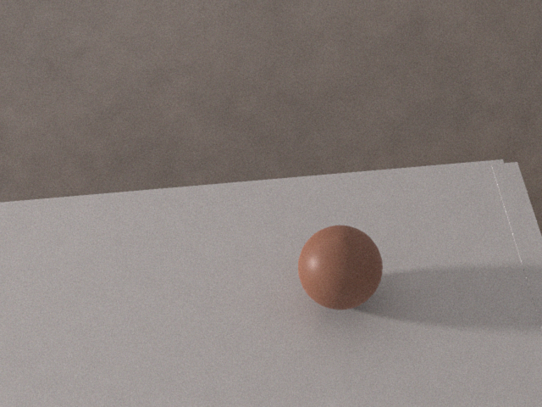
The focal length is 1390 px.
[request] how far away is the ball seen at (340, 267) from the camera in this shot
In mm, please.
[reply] 683 millimetres.
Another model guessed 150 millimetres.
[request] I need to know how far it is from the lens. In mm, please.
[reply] Estimated at 683 millimetres.
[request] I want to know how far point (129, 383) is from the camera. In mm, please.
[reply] The depth is 682 millimetres.
